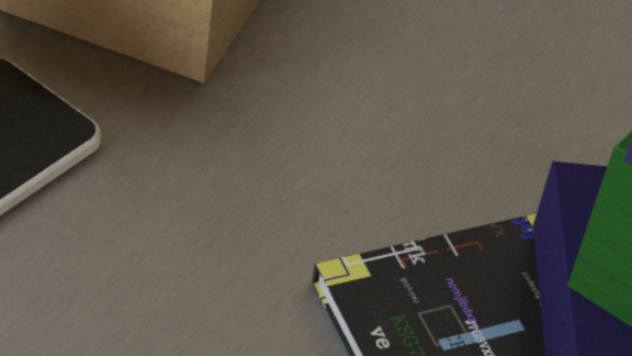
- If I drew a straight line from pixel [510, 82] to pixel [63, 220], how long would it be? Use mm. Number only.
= 229
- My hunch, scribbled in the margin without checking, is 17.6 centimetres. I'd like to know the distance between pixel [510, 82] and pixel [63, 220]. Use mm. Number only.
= 229
